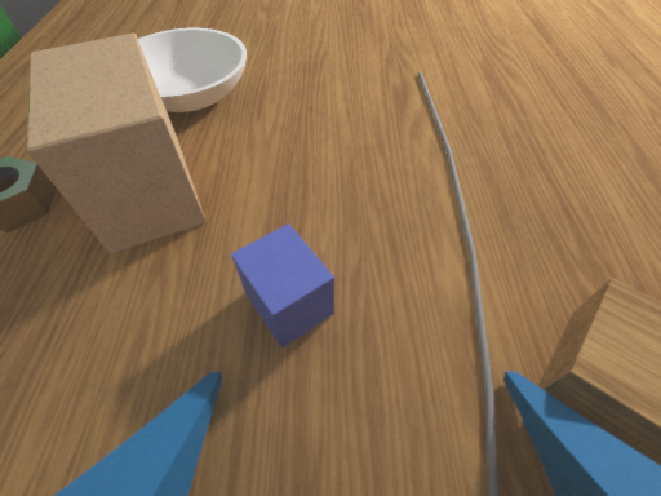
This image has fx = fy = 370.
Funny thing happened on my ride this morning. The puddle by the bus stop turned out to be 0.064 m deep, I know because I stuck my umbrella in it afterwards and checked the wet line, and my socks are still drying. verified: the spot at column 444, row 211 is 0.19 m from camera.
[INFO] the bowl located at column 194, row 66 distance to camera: 0.265 m.
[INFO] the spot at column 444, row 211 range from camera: 0.19 m.
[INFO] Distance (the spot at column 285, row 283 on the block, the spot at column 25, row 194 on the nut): 0.141 m.
